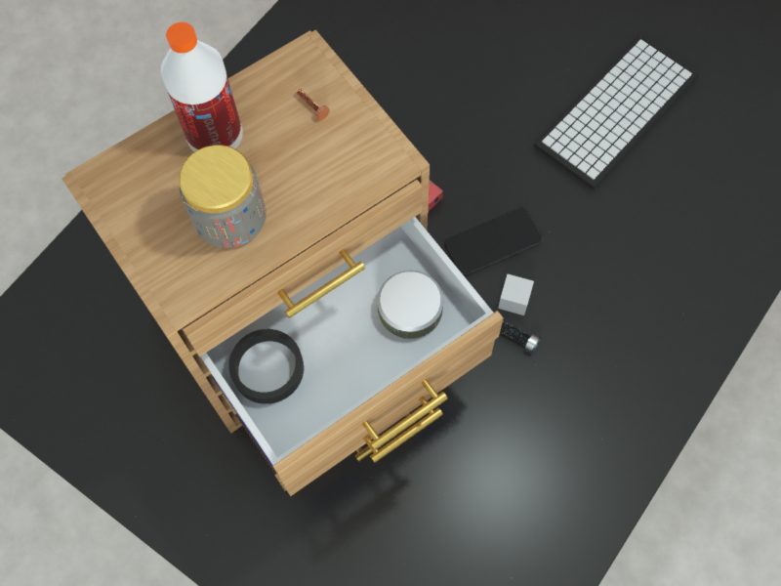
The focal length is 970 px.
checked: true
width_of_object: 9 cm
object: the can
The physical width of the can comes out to 9 cm.
